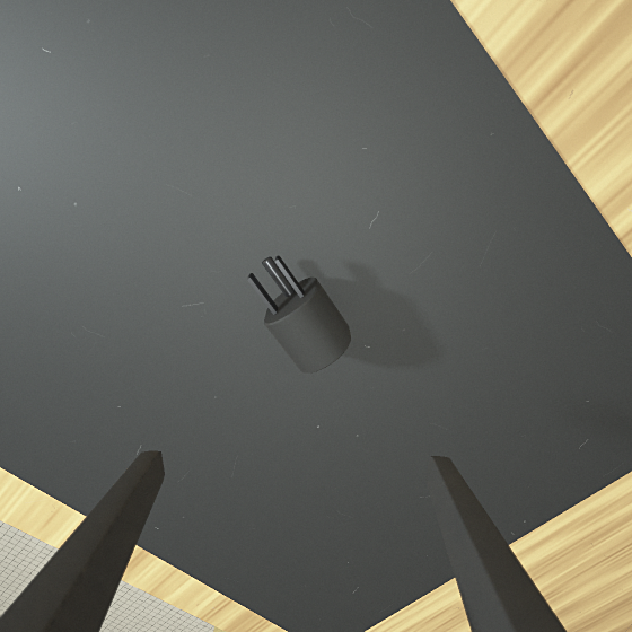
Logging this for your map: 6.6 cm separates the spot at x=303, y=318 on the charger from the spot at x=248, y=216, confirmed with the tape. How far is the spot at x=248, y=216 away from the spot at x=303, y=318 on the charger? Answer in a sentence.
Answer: It comes to 6.6 cm.
